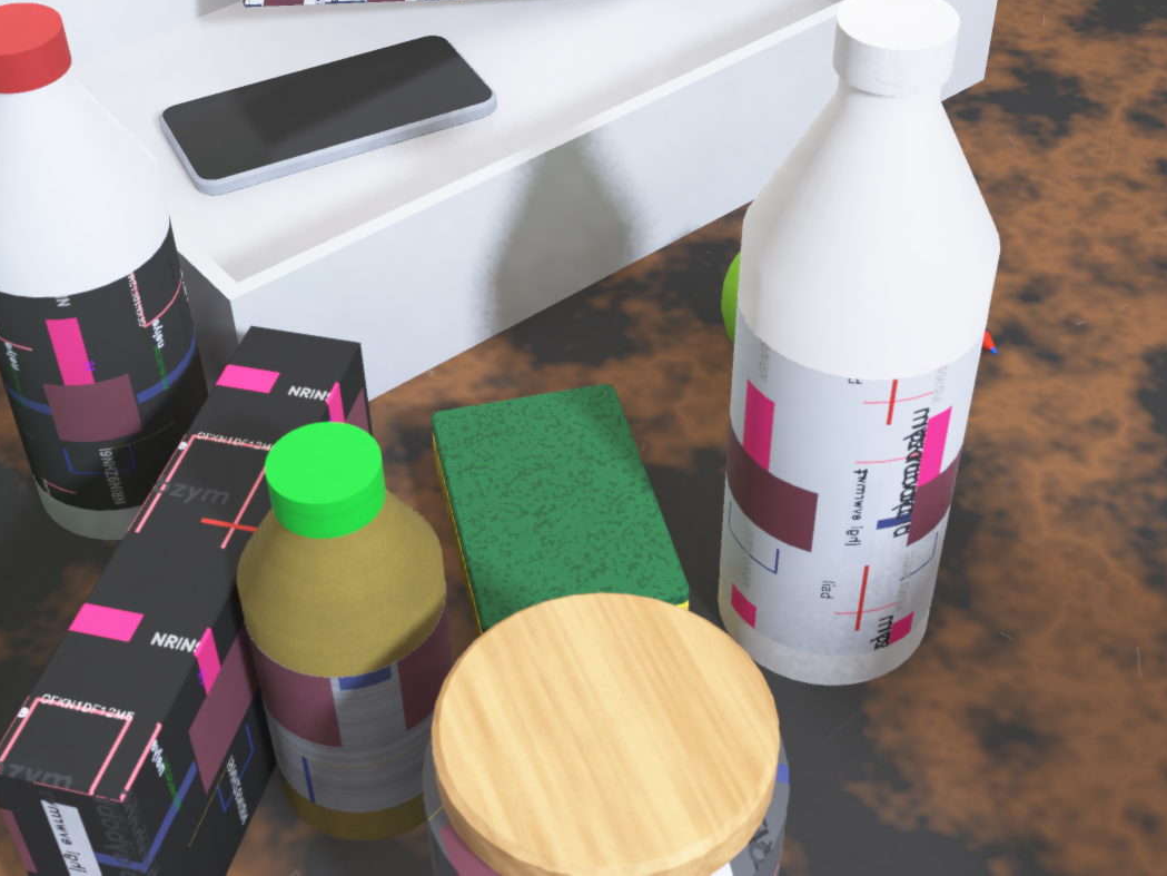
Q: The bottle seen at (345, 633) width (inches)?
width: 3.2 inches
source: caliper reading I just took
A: In reality, the bottle seen at (345, 633) is 3.2 inches wide.
